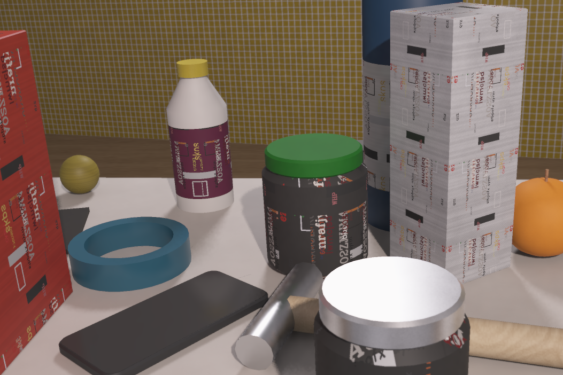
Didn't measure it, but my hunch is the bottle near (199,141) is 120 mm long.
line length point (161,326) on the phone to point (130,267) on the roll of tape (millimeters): 82
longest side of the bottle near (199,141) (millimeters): 153
